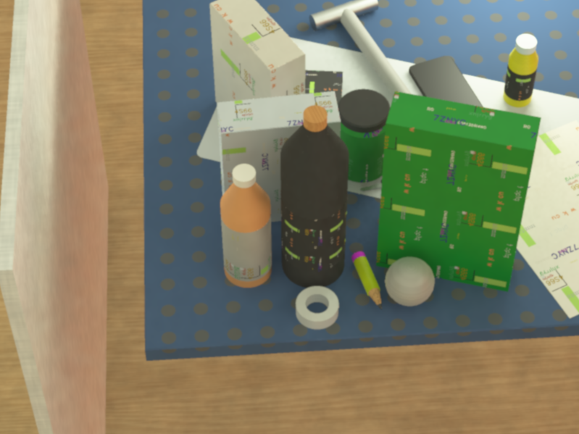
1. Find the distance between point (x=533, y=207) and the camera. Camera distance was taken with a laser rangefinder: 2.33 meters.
2.33 meters
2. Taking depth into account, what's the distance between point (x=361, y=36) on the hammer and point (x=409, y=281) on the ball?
0.53 meters
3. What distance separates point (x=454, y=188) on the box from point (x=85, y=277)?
1.08 meters
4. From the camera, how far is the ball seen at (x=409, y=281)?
2.17 meters
